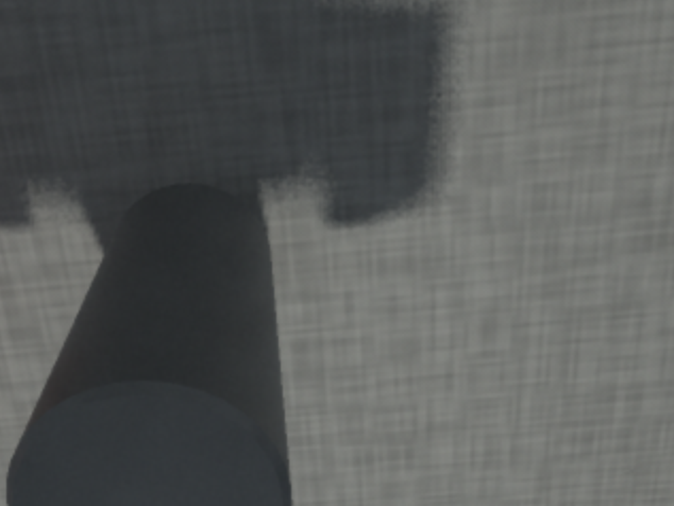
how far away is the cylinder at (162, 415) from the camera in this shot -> roughly 91 mm
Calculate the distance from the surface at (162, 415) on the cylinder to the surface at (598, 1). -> roughly 129 mm
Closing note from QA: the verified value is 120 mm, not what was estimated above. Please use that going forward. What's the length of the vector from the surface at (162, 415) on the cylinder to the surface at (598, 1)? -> 120 mm
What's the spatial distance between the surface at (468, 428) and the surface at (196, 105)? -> roughly 104 mm
